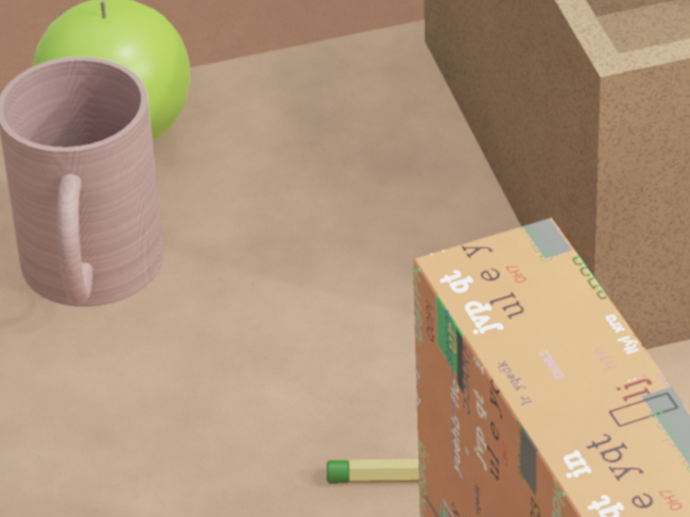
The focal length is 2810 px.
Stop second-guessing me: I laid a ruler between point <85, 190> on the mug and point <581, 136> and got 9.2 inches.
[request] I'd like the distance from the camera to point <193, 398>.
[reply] roughly 51.4 inches
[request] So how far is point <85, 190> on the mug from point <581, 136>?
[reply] 9.2 inches
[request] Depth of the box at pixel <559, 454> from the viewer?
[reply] roughly 38.6 inches
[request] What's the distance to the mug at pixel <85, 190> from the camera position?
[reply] roughly 51.4 inches
